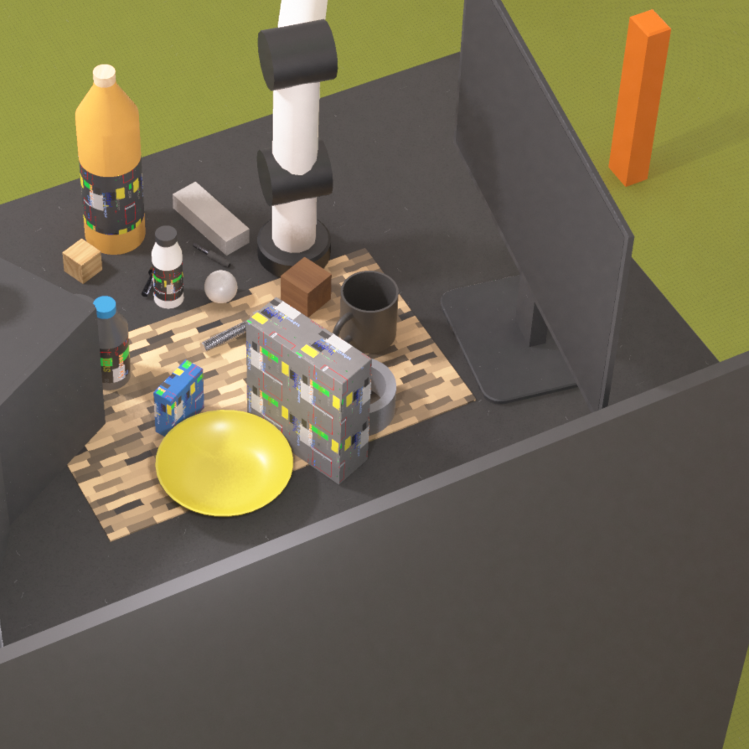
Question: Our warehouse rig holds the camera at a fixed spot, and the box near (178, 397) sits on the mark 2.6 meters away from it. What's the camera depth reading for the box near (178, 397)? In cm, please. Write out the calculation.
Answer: Distance from the camera = 260.0 cm, as given
So the depth is 260.0 cm.
